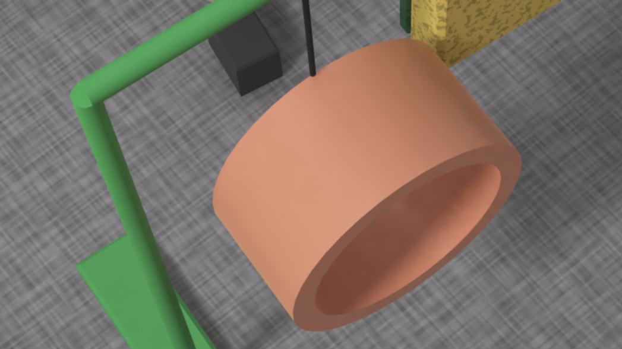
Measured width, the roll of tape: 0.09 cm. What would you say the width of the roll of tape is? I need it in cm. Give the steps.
0.09 cm can't be right, so I'll go by the picture.
Depth ≈ 48.9 cm
Endpoints: (252, 264), (473, 98)
Size in pixels = √((473 - 252)² + (264 - 98)²) = 276 px
Focal length ≈ 1500 px
Actual size = depth · size in pixels / focal length = 48.9 · 276 / 1500 = 9.0 cm
